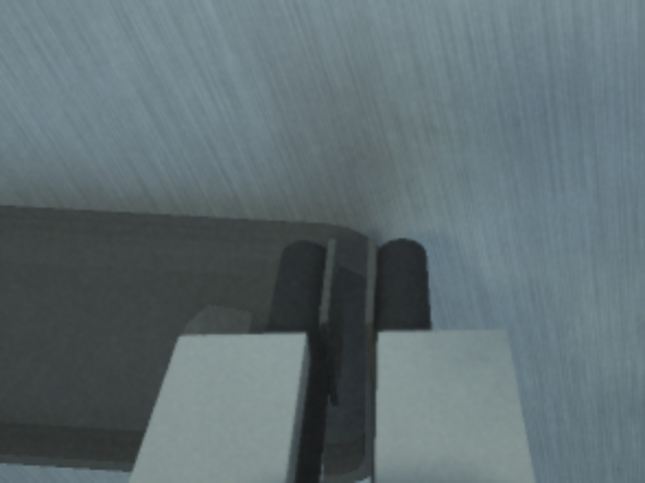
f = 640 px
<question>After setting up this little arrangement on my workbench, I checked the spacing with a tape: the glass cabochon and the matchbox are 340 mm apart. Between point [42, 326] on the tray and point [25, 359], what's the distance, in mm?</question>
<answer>17</answer>
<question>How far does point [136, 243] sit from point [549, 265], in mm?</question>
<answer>95</answer>
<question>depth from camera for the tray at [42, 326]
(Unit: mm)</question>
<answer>182</answer>
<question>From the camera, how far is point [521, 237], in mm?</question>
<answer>144</answer>
